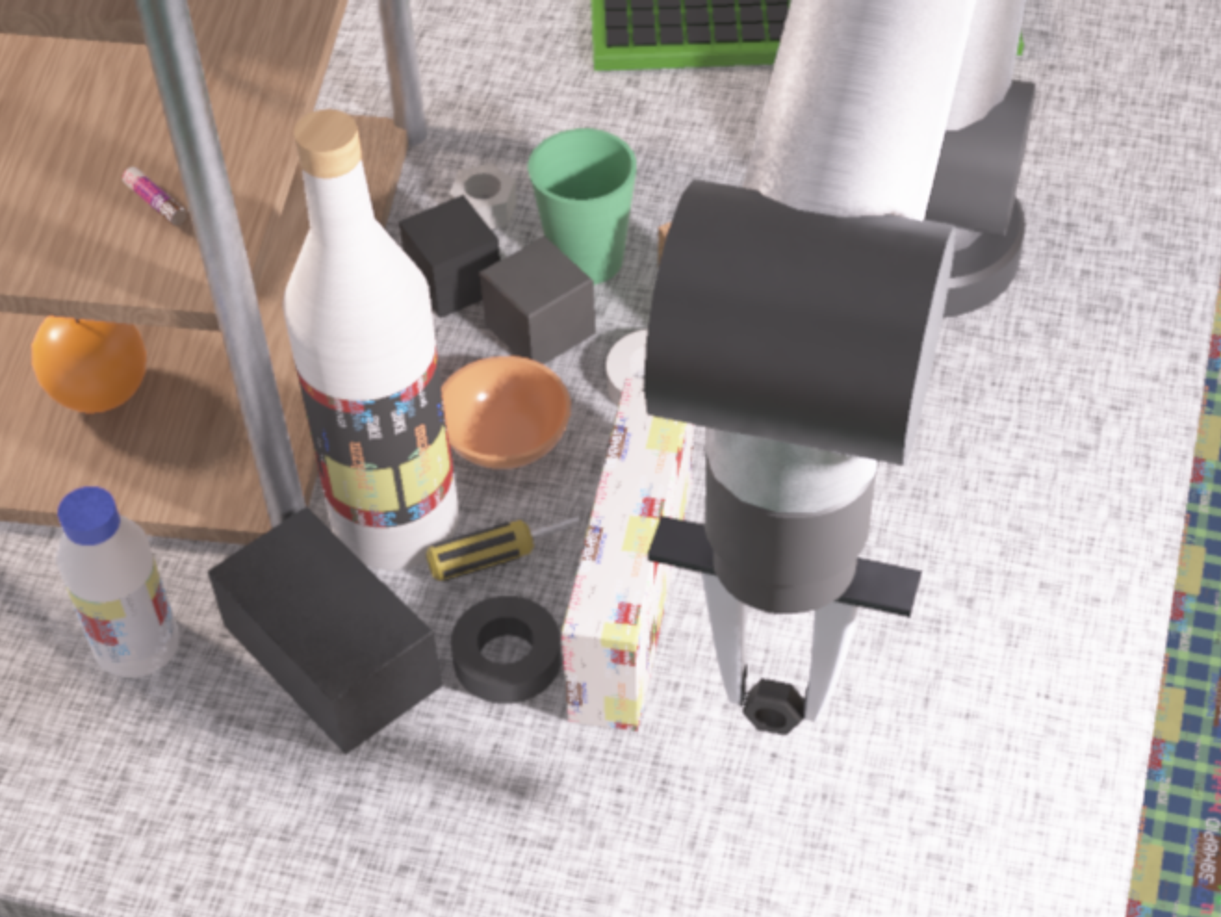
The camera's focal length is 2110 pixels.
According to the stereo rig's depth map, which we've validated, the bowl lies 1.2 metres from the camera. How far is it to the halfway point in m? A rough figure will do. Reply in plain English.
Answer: It works out to 0.6 metres.
